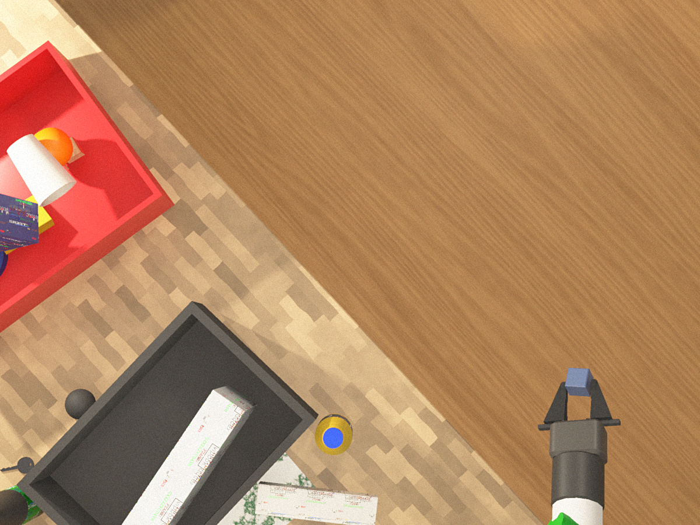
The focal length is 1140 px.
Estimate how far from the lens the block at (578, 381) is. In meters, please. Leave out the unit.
1.58
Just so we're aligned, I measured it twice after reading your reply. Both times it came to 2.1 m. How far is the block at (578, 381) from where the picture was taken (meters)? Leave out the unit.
2.1
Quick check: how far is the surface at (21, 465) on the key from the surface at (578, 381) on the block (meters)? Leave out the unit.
1.19
